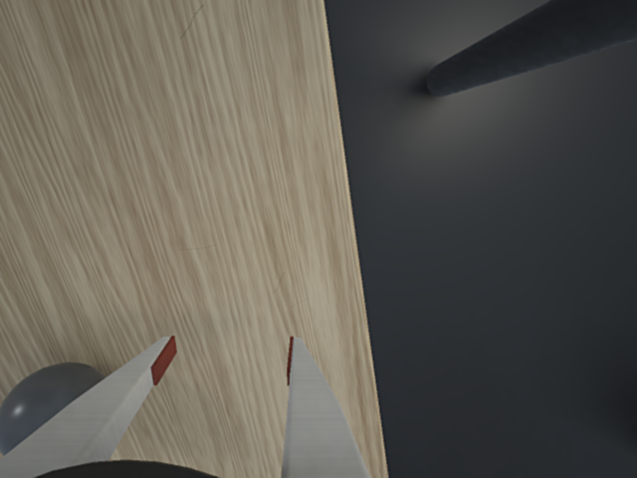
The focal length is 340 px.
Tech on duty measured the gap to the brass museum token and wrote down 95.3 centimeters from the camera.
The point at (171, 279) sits 21 centimeters from the camera.
